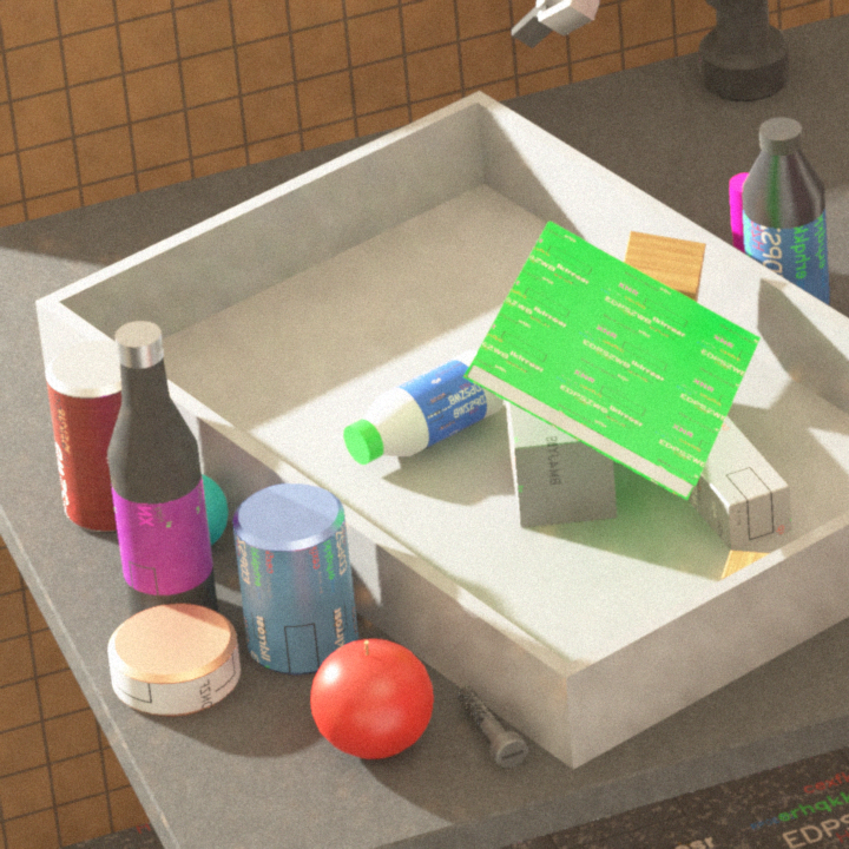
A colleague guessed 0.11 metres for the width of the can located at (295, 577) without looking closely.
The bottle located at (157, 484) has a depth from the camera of 3.84 metres.
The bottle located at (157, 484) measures 0.06 metres across.
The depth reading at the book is 3.94 metres.
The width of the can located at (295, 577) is 0.07 metres.
